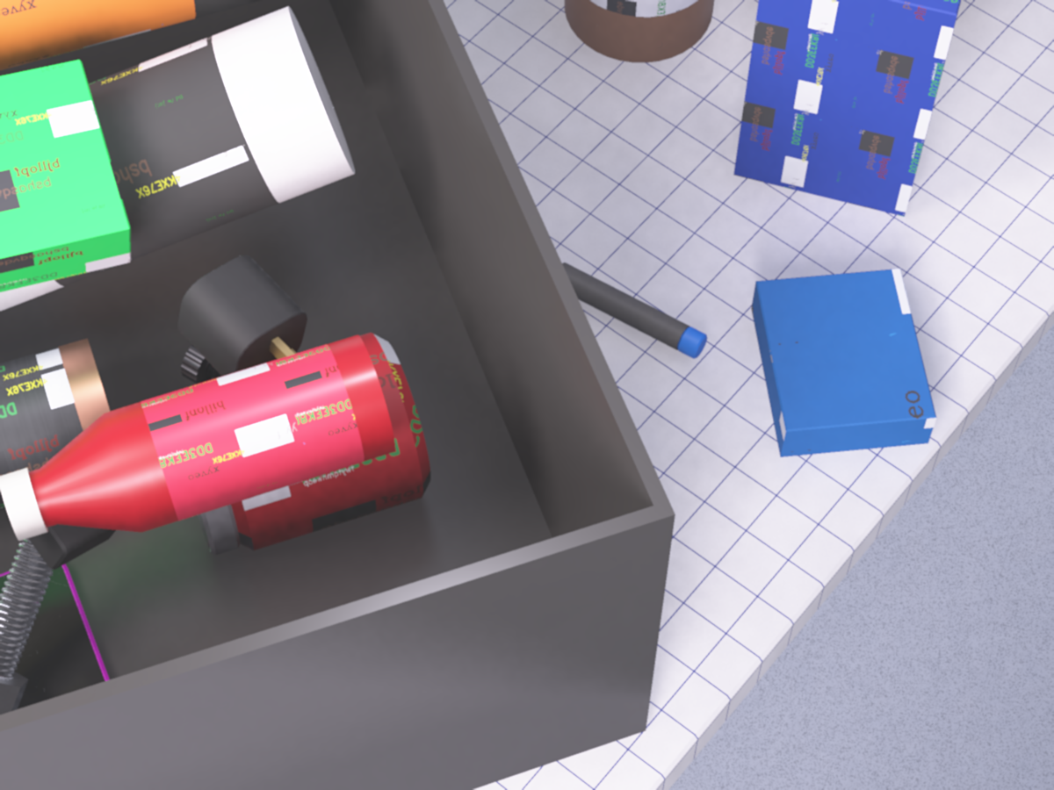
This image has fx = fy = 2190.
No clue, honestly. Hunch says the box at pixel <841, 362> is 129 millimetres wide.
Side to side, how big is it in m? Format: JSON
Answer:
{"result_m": 0.081}
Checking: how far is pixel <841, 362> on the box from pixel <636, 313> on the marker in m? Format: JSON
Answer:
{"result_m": 0.112}
